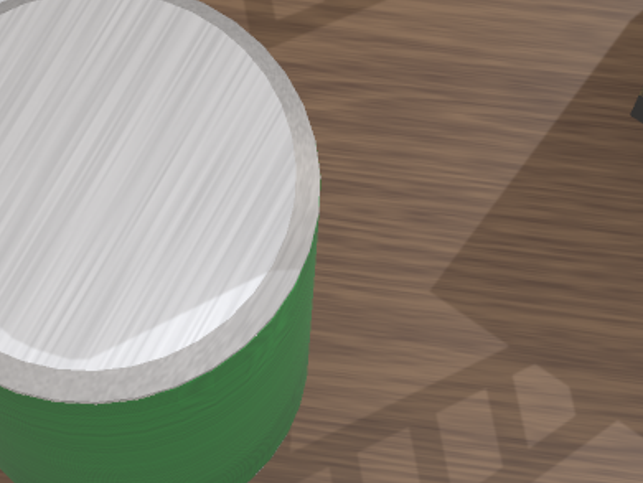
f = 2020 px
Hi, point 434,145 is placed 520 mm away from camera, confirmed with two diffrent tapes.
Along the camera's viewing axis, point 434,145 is 520 mm out.
